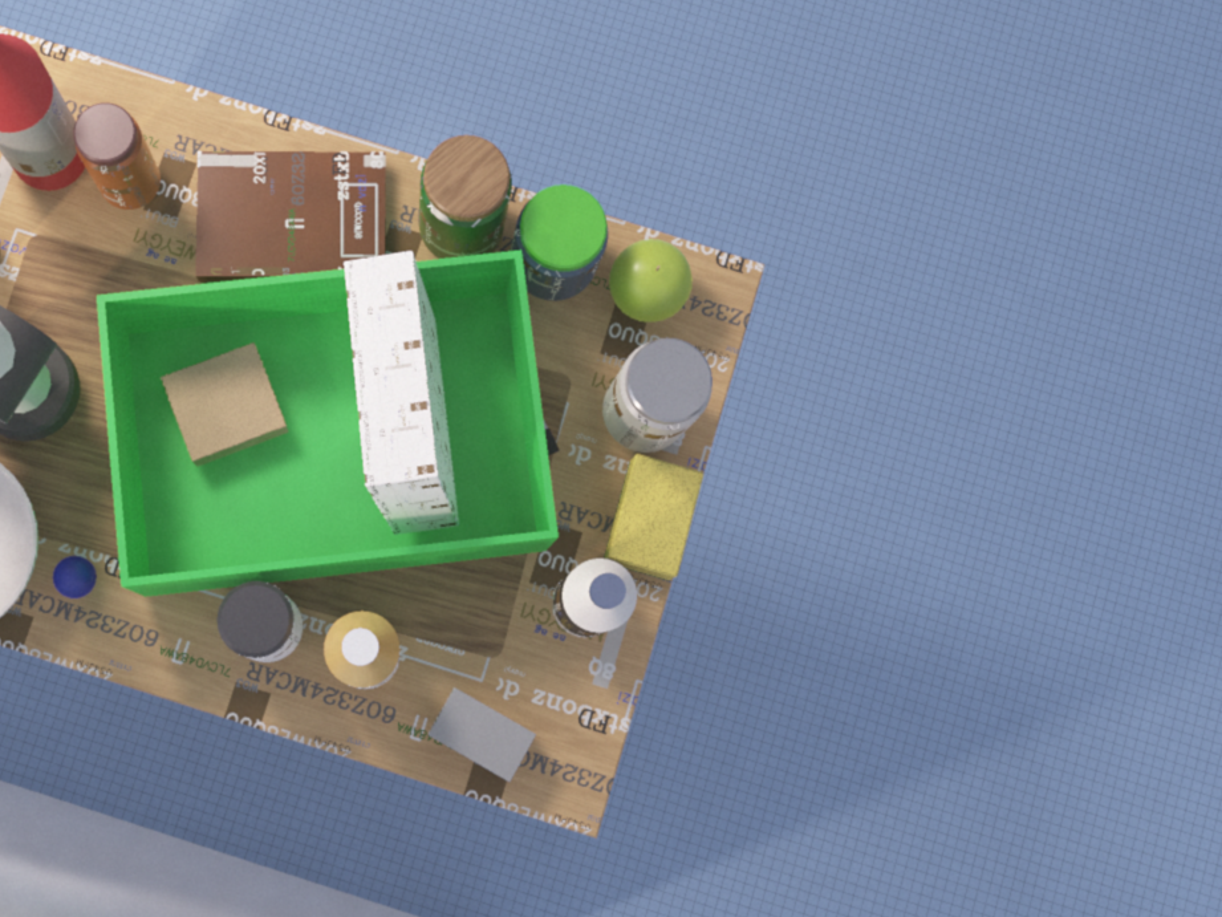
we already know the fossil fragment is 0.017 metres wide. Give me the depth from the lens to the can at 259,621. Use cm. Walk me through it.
Physical span ≈ 7.3 cm
Opposite edges: (219, 607), (299, 634)
Span in the image = √((299 - 219)² + (634 - 607)²) = 84 px
Focal length ≈ 1510 px
Distance = focal length · physical span / span in the image = 1510 · 7.3 / 84 = 131.2 cm
